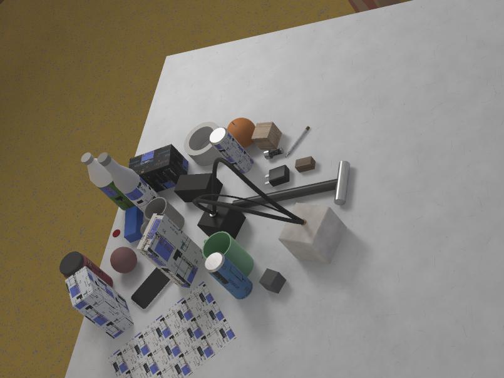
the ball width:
6 cm
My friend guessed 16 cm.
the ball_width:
6 cm
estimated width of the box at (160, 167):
13 cm
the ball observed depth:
280 cm
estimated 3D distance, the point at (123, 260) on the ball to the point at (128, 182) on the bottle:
19 cm
